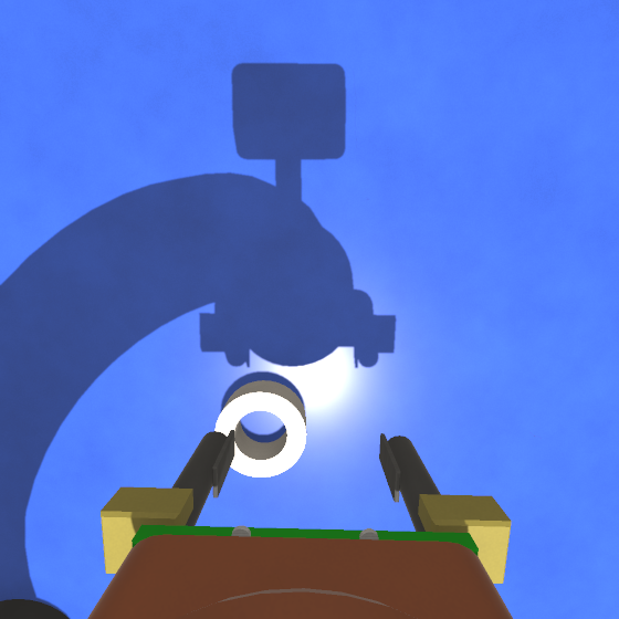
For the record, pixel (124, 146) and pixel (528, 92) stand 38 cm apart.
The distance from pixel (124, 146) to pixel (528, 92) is 38 cm.
